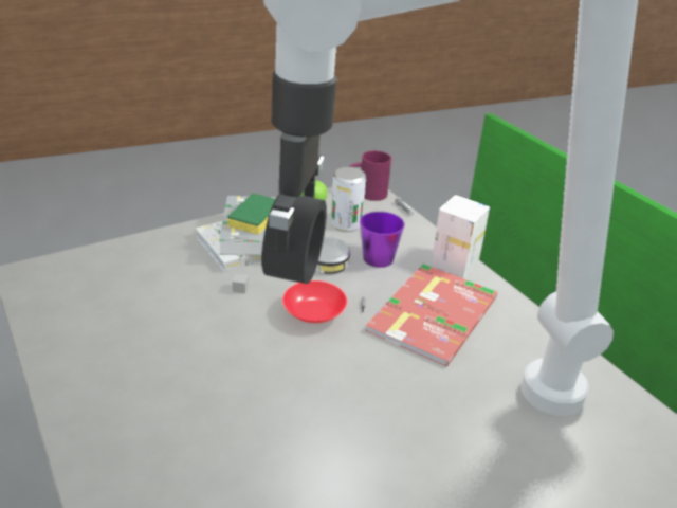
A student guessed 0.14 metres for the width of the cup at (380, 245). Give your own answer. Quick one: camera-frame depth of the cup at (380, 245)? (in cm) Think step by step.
Physical span ≈ 7.4 cm
Edges: (361, 239), (400, 239)
Span in the image = 400 − 361 = 39 px
Focal length ≈ 670 px
Depth = focal length × physical span / span in the image = 670 × 7.4 / 39 = 127.1 cm
